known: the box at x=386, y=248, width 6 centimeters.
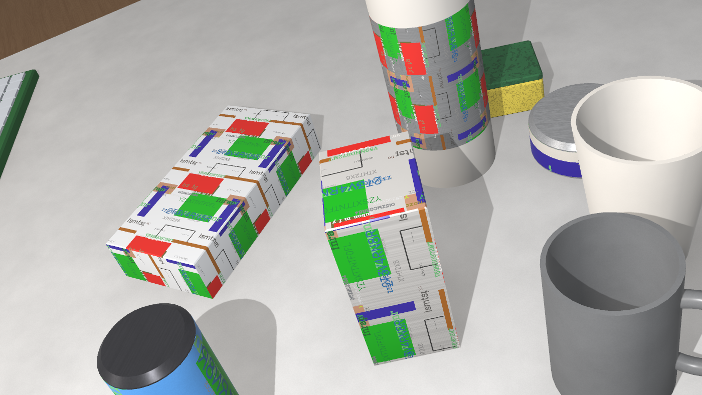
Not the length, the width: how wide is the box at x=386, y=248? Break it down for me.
Physical span = 6.0 cm, as given
So the width is 6.0 cm.
